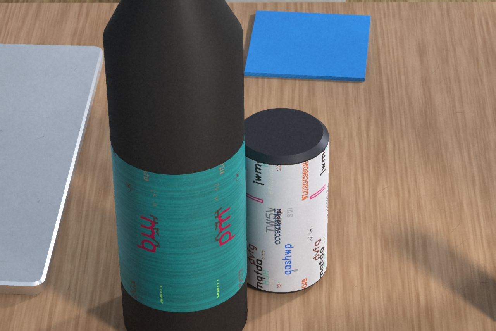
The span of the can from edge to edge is 5.8cm.
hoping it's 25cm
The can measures 5.8cm across.
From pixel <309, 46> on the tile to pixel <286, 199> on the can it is 34.3cm.
